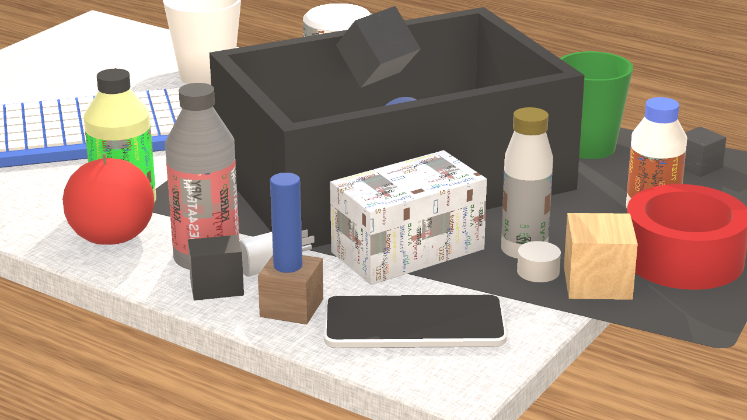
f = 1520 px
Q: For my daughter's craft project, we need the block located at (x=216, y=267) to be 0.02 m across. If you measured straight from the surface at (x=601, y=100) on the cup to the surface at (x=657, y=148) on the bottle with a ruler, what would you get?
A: 0.13 m
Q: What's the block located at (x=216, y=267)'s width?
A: 0.04 m
